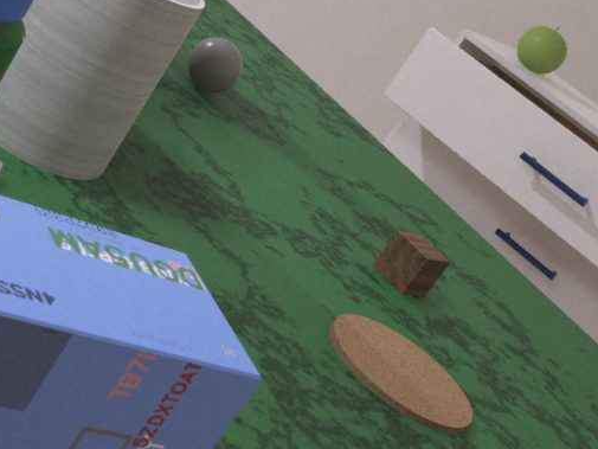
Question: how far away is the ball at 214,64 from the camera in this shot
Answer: 84.8 centimetres

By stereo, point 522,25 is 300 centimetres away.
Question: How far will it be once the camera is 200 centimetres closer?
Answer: 100 centimetres

